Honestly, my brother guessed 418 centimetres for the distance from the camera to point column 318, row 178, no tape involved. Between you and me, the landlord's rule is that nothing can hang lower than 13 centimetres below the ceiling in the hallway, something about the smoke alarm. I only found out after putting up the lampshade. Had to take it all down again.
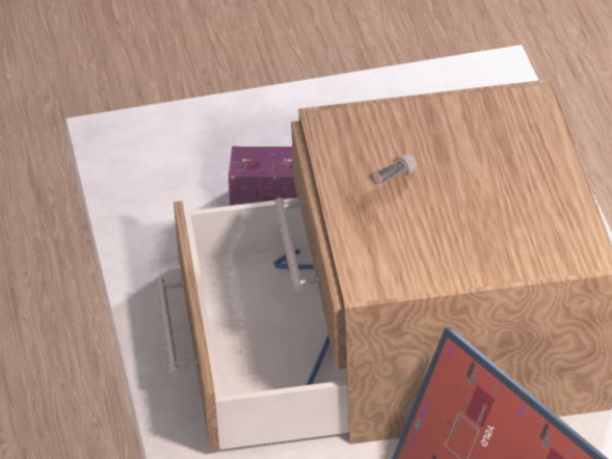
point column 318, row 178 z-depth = 301 centimetres.
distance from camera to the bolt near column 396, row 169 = 299 centimetres.
